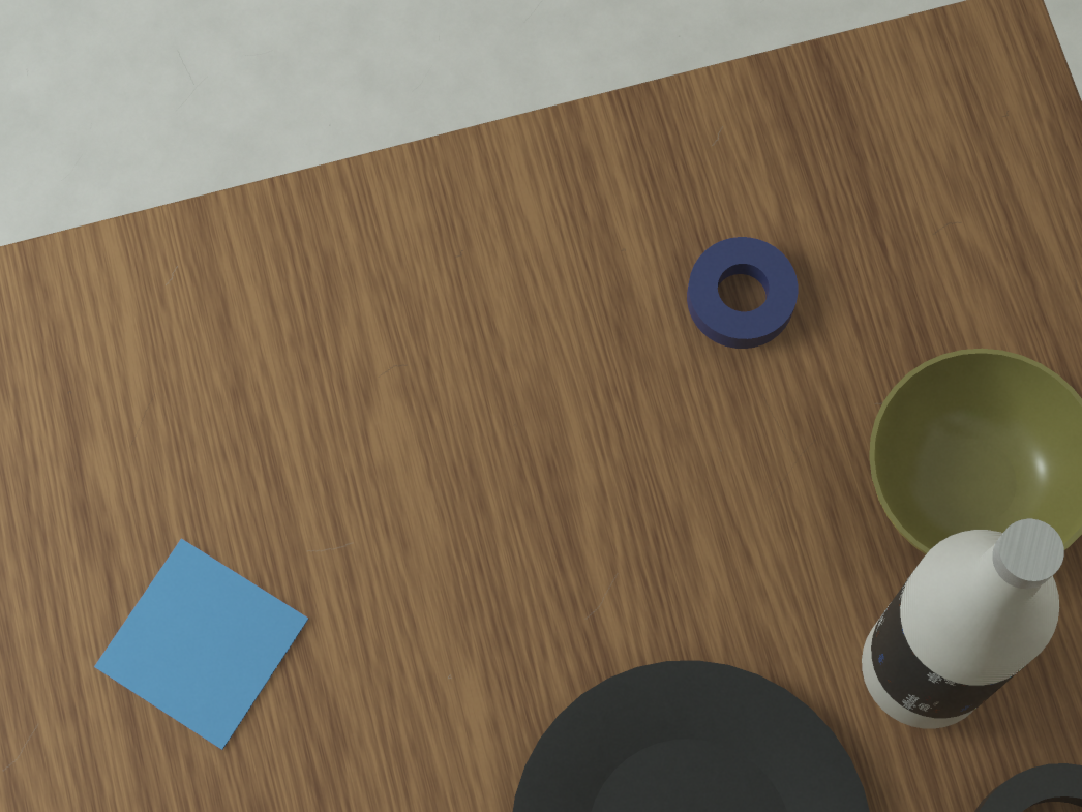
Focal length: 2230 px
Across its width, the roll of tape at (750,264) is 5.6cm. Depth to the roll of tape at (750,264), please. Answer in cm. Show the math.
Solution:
Physical size ~ 5.6 cm (given)
Endpoints: (687, 292), (797, 292)
Apparent size = 797 - 687 = 110 px
Depth = focal length * physical size / apparent size = 2230 * 5.6 / 110 = 113.5 cm
